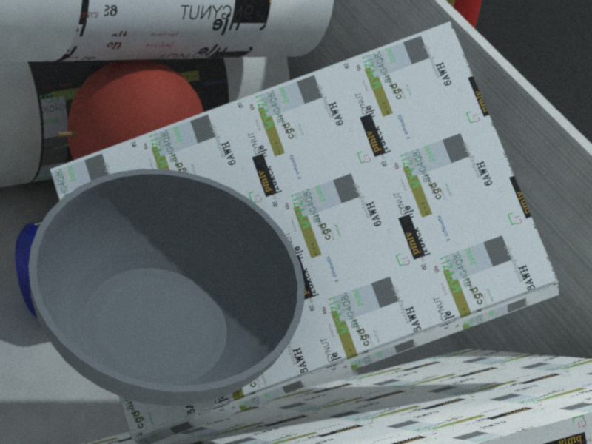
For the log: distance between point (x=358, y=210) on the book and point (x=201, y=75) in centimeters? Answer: Around 26.2cm, point to point.
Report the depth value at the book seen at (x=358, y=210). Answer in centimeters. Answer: Its depth is about 75cm.
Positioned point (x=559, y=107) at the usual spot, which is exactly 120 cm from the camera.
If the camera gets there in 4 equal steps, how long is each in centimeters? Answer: That would be 30cm.
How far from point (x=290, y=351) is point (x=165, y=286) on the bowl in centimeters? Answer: Straight line: 6.4cm.
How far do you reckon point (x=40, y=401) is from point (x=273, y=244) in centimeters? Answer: I get 19.8cm.
